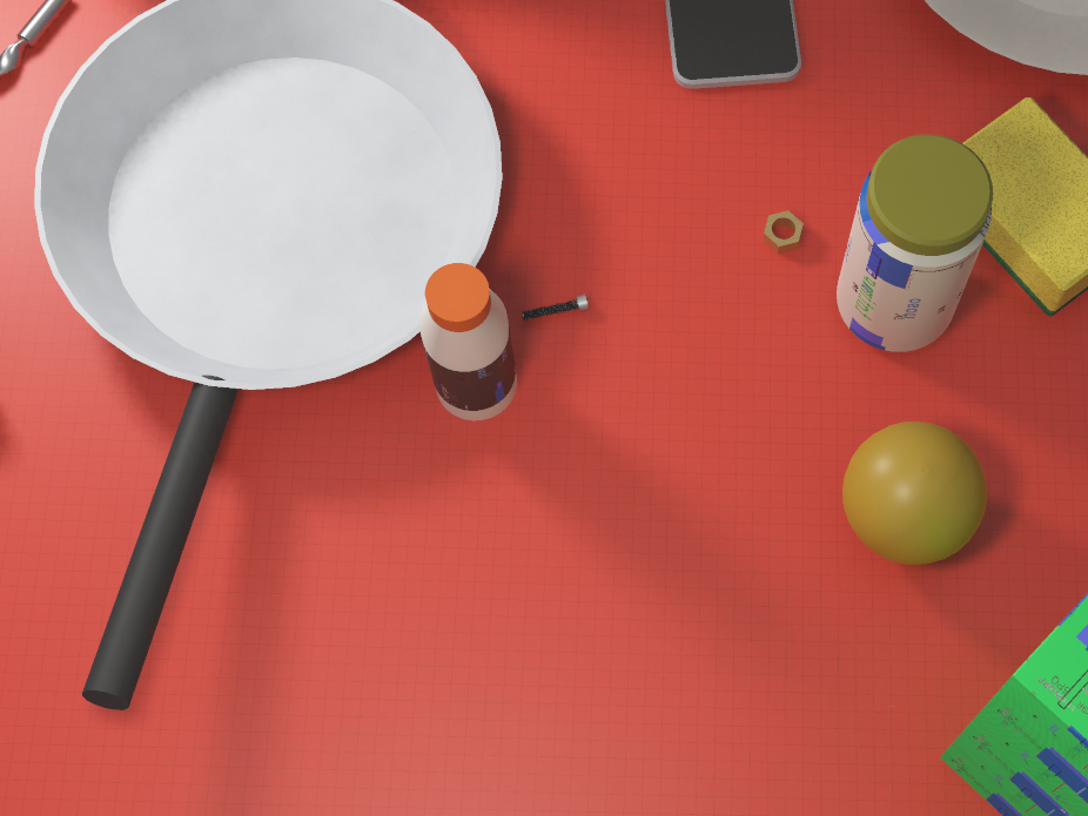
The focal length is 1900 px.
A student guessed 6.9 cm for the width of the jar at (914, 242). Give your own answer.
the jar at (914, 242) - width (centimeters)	6.1
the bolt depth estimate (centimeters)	100.7
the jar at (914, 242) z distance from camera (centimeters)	88.9
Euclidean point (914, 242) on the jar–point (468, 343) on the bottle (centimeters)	21.6
